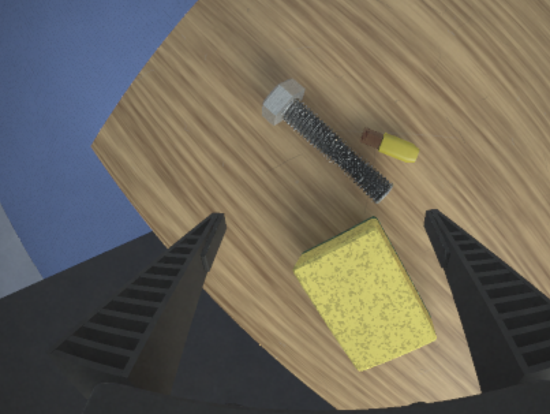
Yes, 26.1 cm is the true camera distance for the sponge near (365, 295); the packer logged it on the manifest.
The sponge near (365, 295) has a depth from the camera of 26.1 cm.
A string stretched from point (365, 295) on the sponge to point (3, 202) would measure 201.9 cm.
